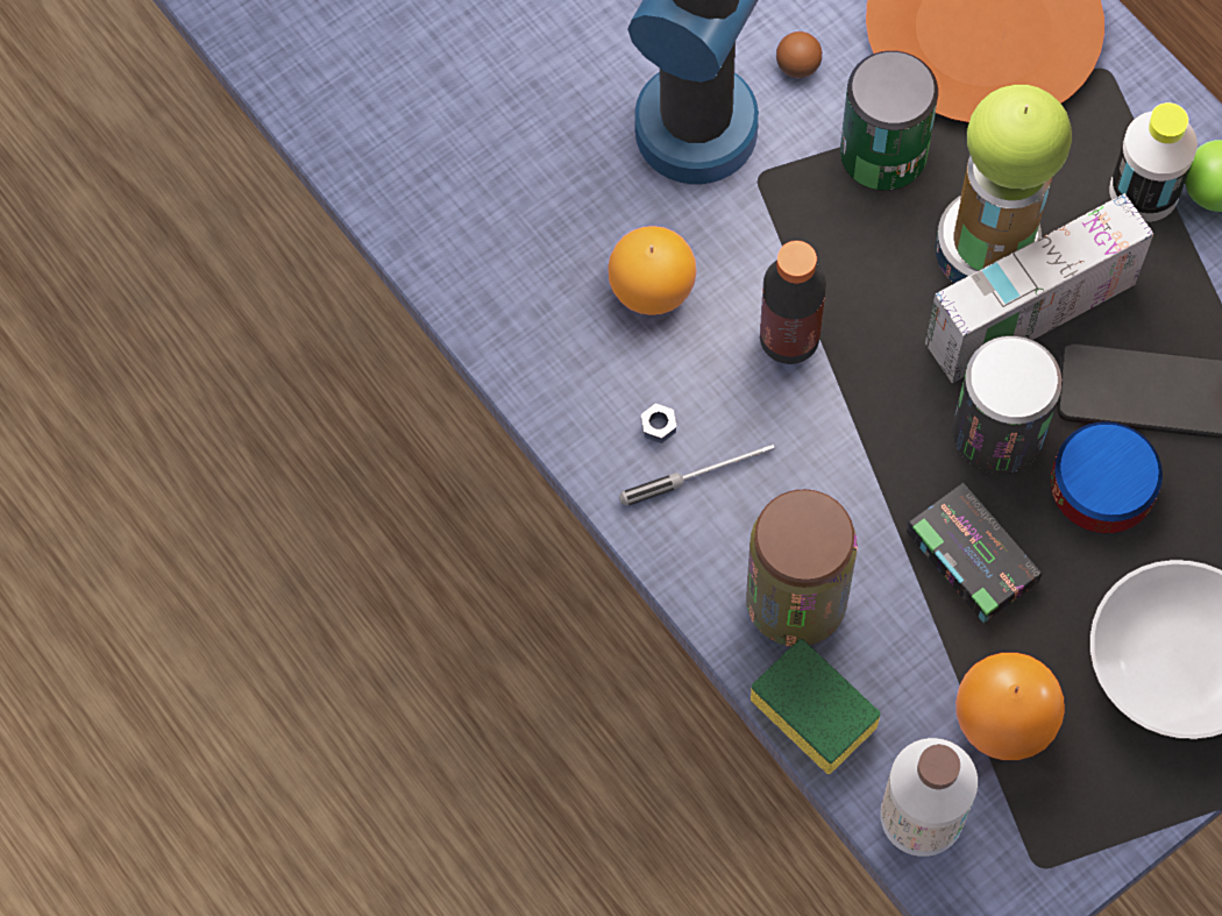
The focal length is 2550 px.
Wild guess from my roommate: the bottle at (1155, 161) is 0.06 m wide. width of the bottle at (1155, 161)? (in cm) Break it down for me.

Depth ≈ 206.5 cm
Edge pixels: (1122, 148), (1187, 173)
Apparent span = √((1187 - 1122)² + (173 - 148)²) = 70 px
True span = depth · apparent span / focal length = 206.5 · 70 / 2550 = 5.7 cm
